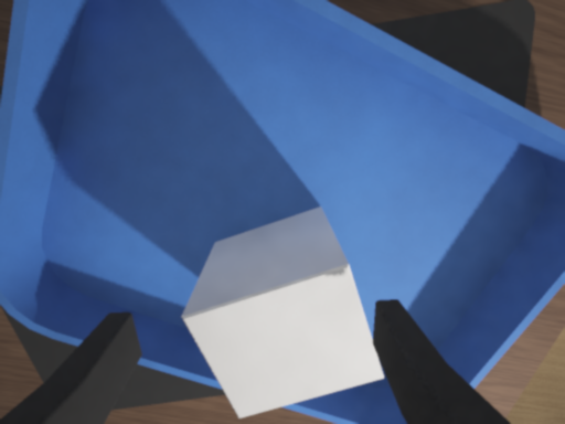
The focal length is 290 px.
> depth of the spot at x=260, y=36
That's 134 millimetres.
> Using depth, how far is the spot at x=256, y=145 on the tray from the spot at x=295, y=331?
90 millimetres
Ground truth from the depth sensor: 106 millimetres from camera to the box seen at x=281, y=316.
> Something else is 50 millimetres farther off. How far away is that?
That would be 156 millimetres.
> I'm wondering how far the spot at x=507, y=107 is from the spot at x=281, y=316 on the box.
It comes to 121 millimetres.
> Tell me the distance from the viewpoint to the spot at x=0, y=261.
That's 139 millimetres.
